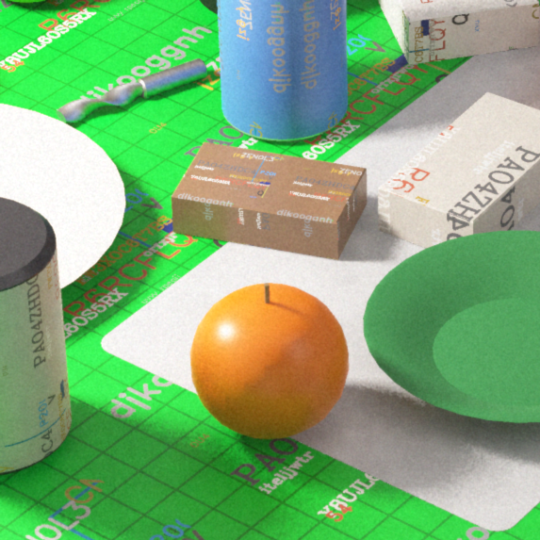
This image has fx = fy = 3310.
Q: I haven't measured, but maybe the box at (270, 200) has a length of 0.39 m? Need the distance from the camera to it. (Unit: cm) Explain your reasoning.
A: True span ≈ 9.2 cm
Edge pixels: (178, 185), (360, 215)
Span in pixels = √((360 − 178)² + (215 − 185)²) = 184 px
Depth = focal length × true span ÷ span in pixels = 3310 × 9.2 ÷ 184 = 165.5 cm
